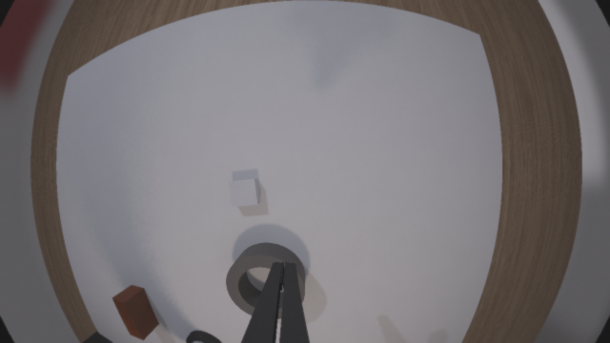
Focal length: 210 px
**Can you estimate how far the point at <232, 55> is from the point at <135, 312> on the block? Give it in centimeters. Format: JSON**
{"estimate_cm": 52.8}

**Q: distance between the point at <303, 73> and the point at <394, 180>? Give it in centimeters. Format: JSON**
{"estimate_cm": 21.3}

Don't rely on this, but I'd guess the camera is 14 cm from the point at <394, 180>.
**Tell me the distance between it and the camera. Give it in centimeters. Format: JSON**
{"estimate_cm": 29.8}

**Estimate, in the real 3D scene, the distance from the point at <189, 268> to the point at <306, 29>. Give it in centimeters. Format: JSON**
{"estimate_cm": 45.9}

